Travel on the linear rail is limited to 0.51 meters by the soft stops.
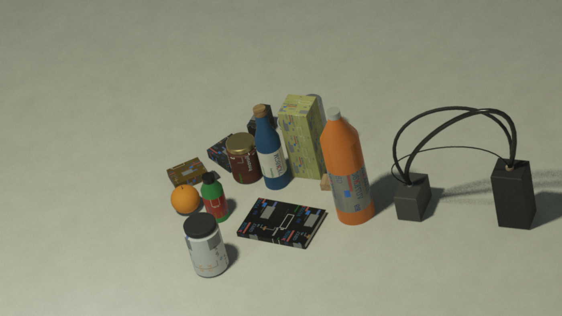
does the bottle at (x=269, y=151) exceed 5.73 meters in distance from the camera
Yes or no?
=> no
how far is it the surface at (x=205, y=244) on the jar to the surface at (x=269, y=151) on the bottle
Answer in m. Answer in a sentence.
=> Taking depth into account, the surface at (x=205, y=244) on the jar and the surface at (x=269, y=151) on the bottle are 0.31 meters apart.
